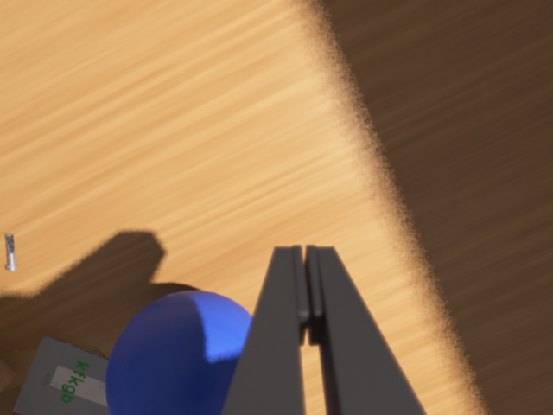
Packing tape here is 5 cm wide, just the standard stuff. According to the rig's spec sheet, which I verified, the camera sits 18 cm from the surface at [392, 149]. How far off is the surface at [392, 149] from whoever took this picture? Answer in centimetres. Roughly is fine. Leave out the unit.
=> 18
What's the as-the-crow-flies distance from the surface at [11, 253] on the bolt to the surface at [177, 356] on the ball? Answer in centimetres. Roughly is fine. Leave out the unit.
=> 11
